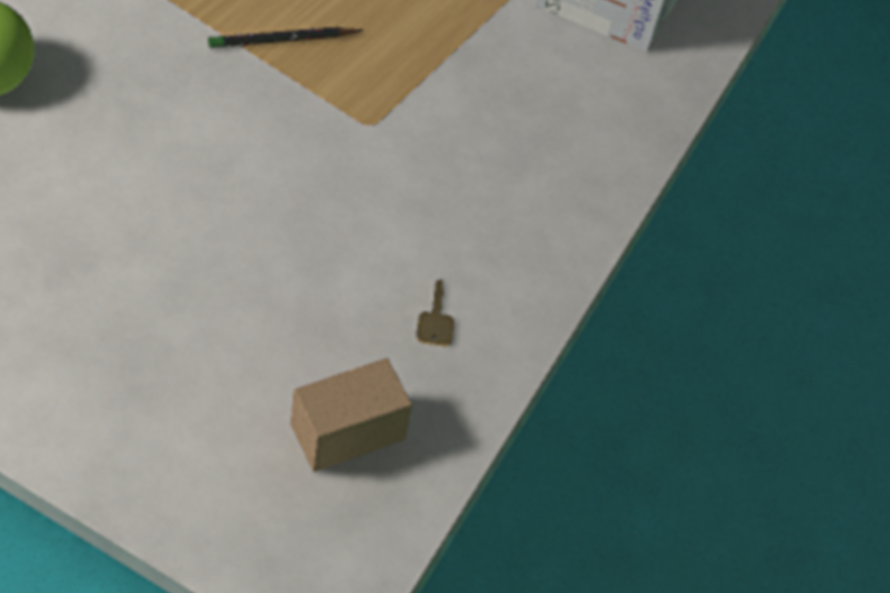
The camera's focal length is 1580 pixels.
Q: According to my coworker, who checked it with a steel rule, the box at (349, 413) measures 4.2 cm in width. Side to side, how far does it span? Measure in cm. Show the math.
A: Actual span = 4.2 cm, as given
So the width is 4.2 cm.
